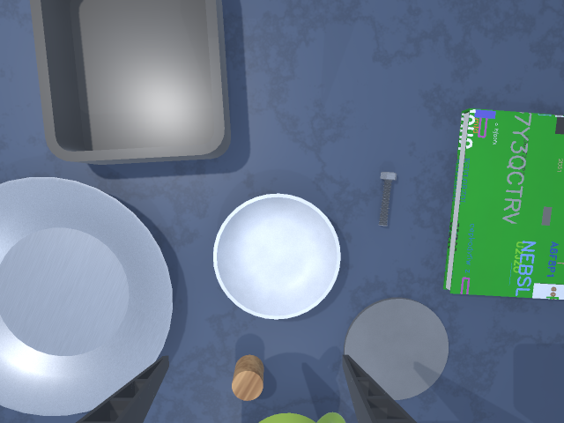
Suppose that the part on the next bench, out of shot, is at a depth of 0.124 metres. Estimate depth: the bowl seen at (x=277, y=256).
0.307 metres
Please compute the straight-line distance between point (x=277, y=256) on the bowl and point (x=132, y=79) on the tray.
0.198 metres
